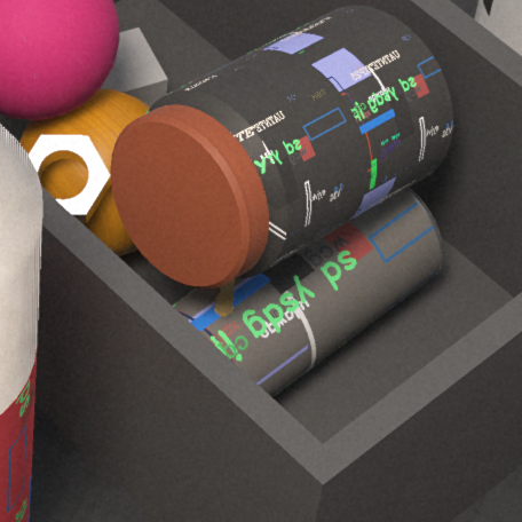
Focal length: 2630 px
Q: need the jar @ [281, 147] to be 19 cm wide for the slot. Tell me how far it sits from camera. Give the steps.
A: True size: about 7.5 cm
Opposite edges: (237, 58), (326, 234)
Size in pixels = sqrt((326 - 237)^2 + (234 - 58)^2) = 197 px
Depth = focal length * true size / size in pixels = 2630 * 7.5 / 197 = 100.1 cm
